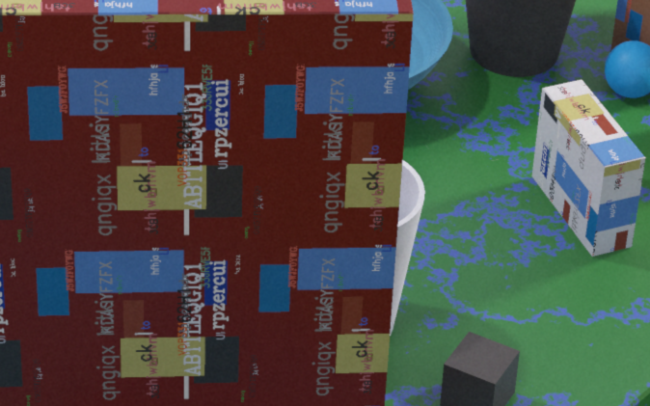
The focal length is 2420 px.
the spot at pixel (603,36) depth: 164.1 cm
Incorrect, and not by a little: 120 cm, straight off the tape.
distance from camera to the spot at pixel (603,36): 120 cm
